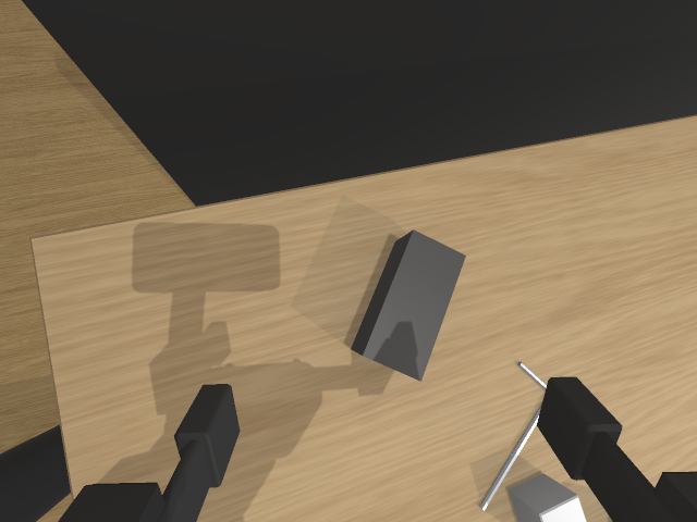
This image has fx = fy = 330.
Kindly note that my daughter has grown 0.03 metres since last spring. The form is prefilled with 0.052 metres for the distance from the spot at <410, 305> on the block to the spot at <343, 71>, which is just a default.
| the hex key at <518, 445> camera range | 0.203 metres |
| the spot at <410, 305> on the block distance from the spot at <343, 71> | 0.349 metres |
